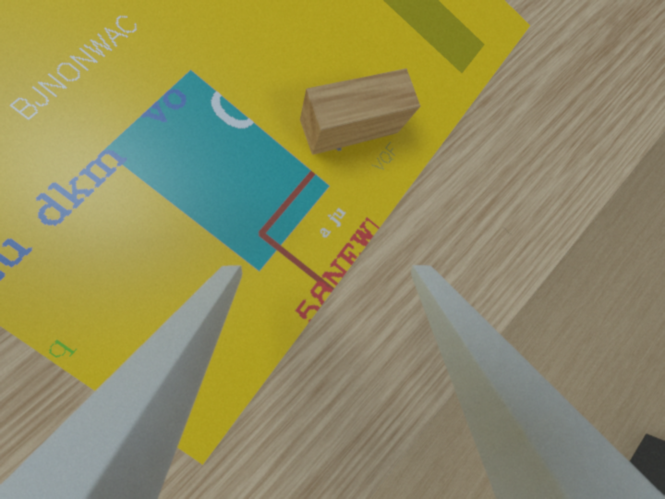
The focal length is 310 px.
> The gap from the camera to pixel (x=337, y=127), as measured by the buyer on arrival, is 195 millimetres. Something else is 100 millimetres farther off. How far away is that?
295 millimetres.
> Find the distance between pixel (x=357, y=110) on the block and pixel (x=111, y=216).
172 millimetres.
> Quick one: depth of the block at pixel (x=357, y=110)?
197 millimetres.
